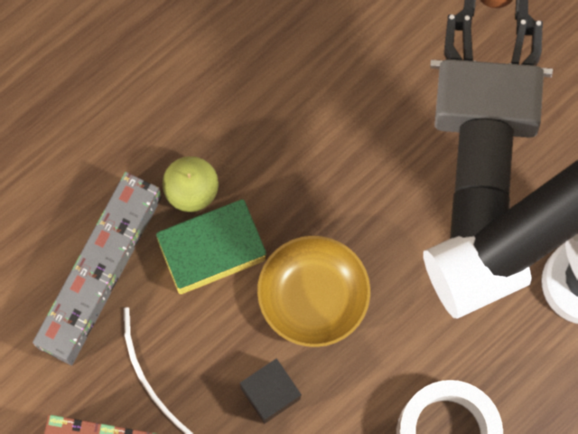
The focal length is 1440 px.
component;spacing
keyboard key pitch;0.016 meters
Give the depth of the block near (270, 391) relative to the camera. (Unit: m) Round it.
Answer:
I'd say 1.5 meters.
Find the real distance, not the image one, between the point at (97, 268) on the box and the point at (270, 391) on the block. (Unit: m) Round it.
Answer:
It's about 0.2 meters.
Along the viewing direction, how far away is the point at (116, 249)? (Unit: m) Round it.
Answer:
Around 1.5 meters.
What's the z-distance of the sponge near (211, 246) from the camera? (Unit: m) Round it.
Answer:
1.6 meters from the camera.
